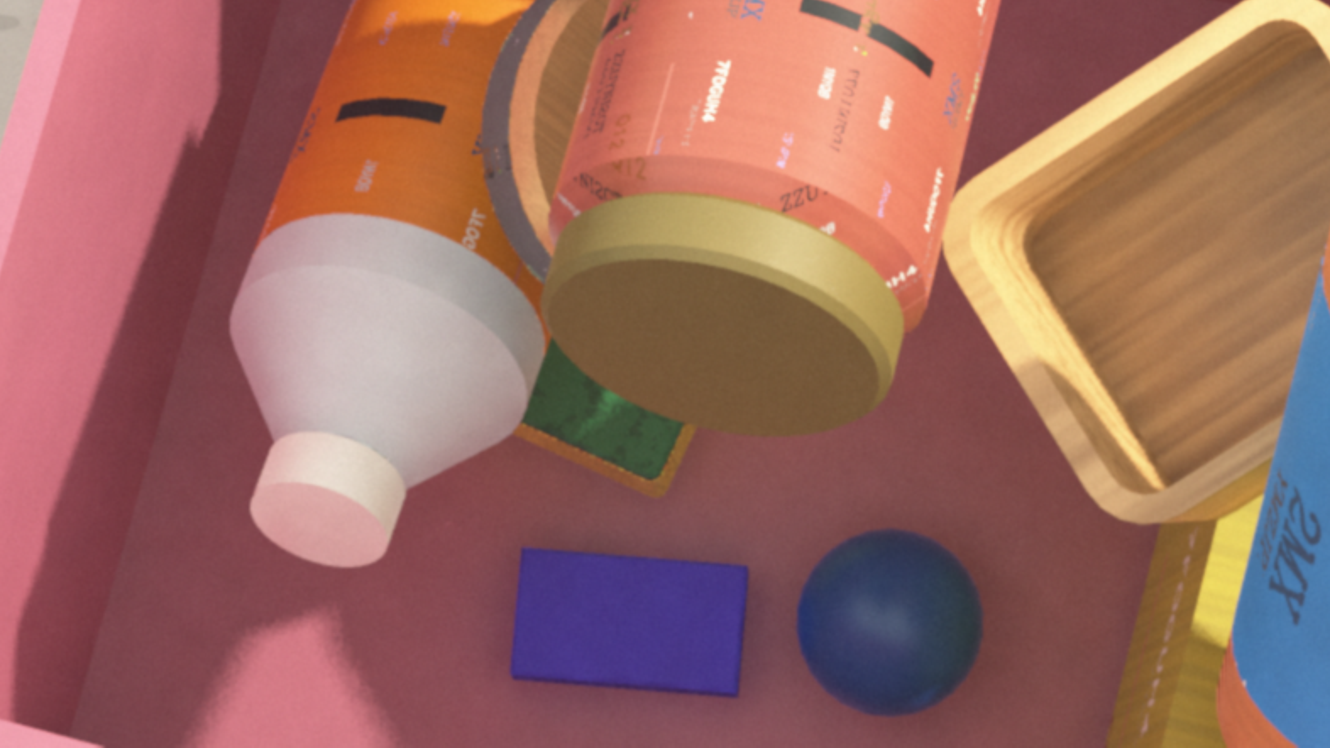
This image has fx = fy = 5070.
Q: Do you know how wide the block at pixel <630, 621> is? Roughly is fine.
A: about 3 centimetres
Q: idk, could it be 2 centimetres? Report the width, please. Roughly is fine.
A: about 3 centimetres
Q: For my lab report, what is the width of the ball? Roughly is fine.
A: about 4 centimetres
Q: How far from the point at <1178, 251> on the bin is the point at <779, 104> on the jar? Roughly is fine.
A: about 15 centimetres
